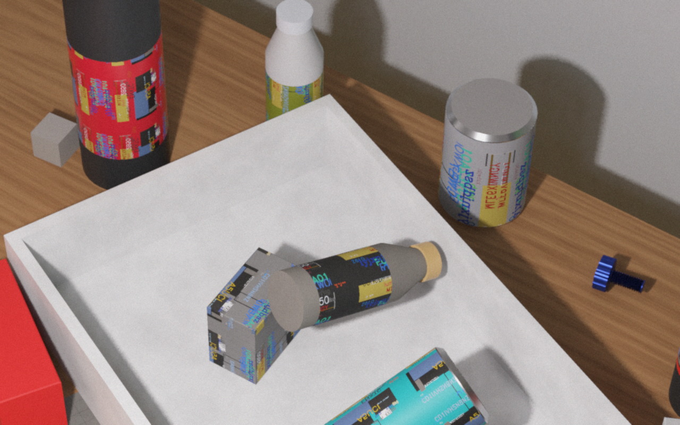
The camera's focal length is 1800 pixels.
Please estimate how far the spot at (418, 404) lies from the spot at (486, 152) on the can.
0.26 metres
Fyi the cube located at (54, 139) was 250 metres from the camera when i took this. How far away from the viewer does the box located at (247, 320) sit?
1.35 metres
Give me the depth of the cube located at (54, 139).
It looks closer to 1.53 metres, so I'd double-check that 250 metres.
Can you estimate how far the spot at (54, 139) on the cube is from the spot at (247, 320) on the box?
0.29 metres
